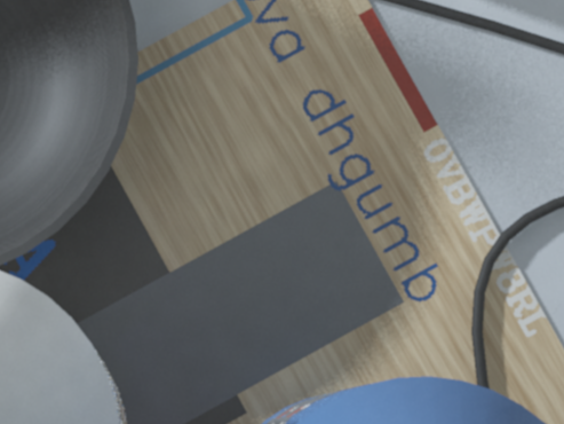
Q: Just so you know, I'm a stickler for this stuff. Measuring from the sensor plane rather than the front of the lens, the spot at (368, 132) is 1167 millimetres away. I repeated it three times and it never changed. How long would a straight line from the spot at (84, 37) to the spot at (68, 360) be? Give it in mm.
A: 348 millimetres
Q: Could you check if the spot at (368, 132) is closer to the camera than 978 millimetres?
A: no
